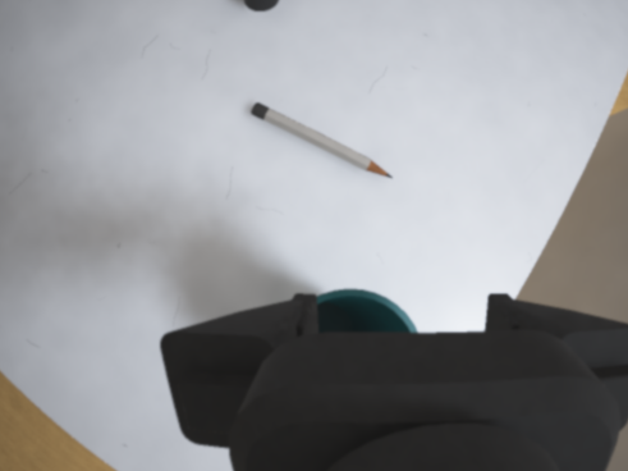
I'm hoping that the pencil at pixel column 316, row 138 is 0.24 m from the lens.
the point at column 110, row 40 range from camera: 0.276 m
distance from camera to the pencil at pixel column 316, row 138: 0.274 m
